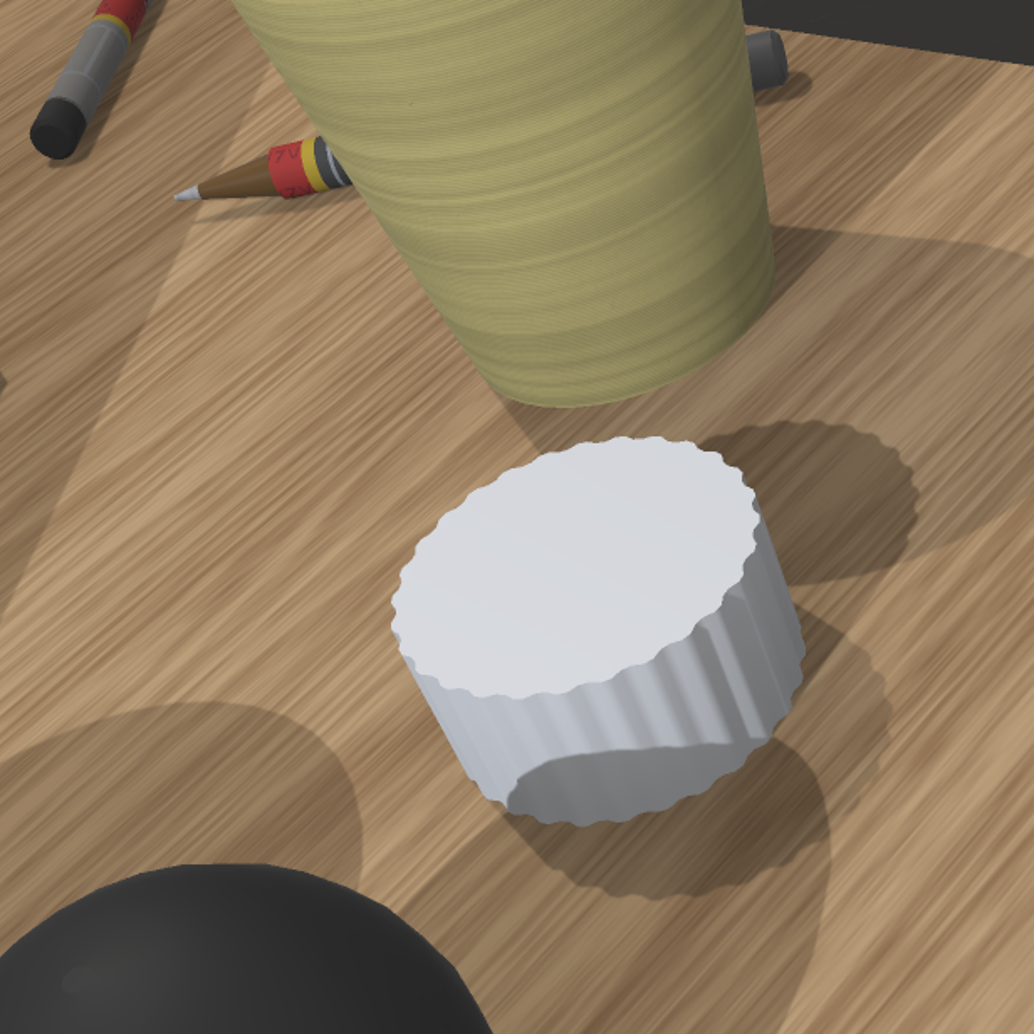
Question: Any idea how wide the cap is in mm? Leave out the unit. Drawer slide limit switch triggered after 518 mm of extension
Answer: 47

